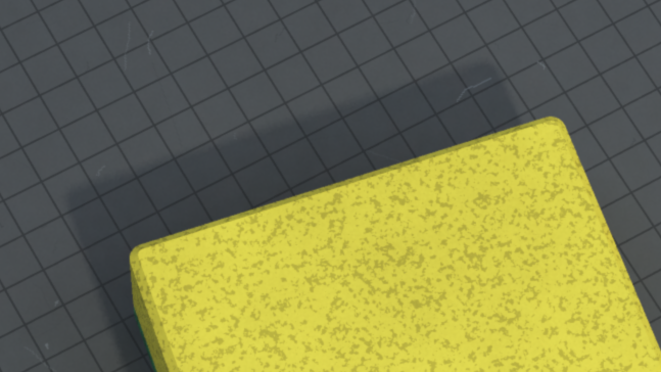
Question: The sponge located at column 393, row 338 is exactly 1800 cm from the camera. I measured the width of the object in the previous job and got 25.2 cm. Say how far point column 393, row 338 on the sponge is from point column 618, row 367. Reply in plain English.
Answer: roughly 5.1 cm

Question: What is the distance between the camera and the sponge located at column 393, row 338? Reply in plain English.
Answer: About 65.2 cm, going by the photo. Is 1800 cm a typo?

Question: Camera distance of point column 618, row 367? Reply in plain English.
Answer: I'd say 65.1 cm.

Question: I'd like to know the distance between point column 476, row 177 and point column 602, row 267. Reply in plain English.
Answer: I'd say 3.6 cm.

